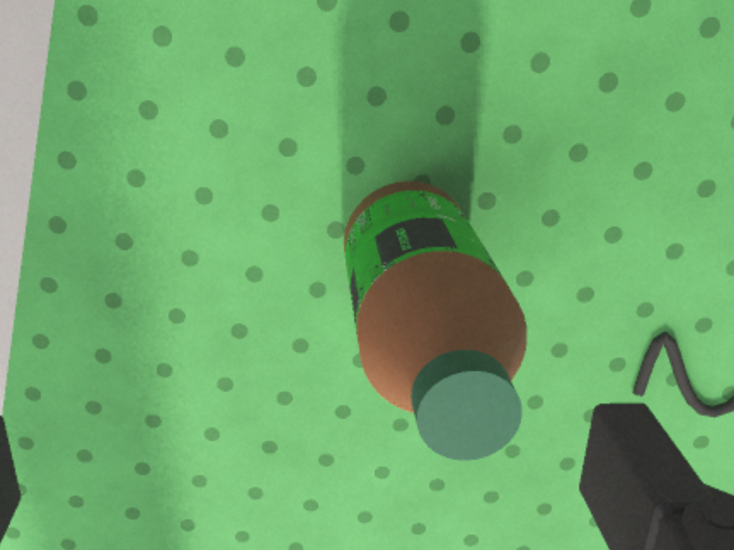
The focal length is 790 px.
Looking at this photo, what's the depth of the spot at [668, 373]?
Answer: 0.4 m
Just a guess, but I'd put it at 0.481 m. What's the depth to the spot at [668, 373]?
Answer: 0.4 m
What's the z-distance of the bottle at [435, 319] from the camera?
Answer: 0.244 m
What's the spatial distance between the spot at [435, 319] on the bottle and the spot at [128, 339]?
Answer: 0.186 m
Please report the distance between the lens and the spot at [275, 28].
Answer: 0.323 m
